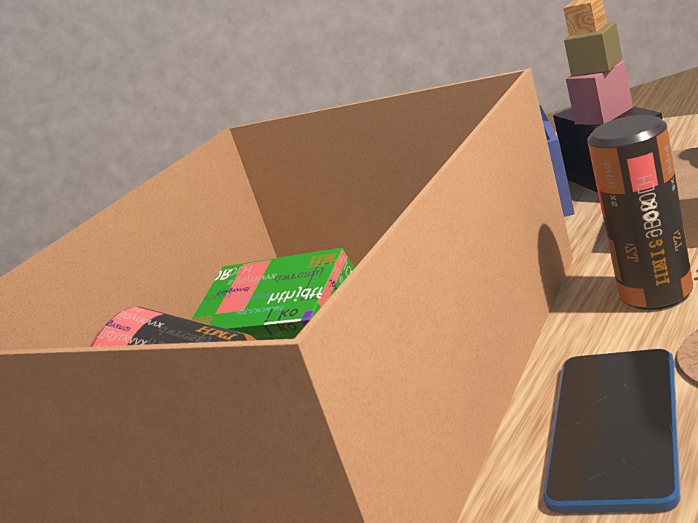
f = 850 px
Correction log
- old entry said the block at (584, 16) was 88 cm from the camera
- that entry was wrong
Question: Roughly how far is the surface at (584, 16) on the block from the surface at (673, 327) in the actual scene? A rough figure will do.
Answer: roughly 33 cm

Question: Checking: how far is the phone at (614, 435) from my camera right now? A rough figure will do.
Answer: Looks like 49 cm.

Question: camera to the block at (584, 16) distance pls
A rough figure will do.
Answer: Estimated at 78 cm.

